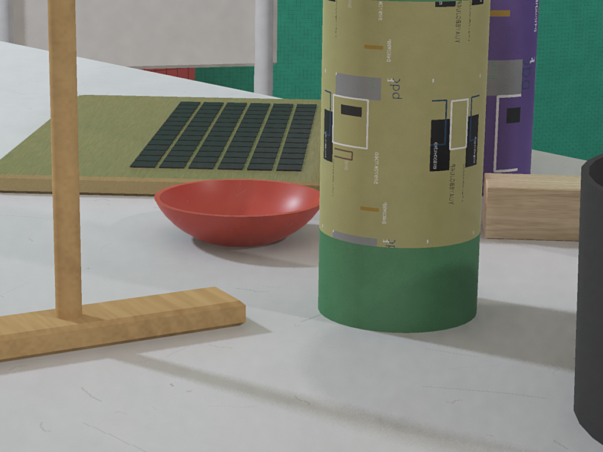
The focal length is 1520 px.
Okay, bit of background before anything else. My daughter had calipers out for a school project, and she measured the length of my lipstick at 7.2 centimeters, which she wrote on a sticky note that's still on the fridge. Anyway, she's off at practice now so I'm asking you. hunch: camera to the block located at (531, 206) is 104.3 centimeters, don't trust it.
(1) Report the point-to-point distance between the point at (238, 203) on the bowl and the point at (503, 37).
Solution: 19.8 centimeters
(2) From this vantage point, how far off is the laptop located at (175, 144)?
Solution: 105.6 centimeters
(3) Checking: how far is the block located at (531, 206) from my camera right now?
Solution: 85.5 centimeters
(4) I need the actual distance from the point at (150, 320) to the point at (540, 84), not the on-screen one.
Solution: 376.6 centimeters
